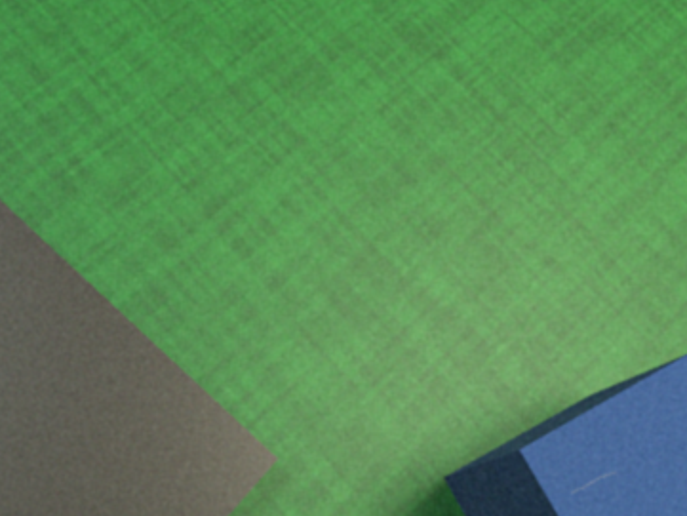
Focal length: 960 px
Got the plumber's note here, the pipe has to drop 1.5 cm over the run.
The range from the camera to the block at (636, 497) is 13.6 cm.
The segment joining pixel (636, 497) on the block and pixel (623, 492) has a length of 0.2 cm.
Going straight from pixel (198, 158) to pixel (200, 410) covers 4.7 cm.
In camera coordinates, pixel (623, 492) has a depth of 13.6 cm.
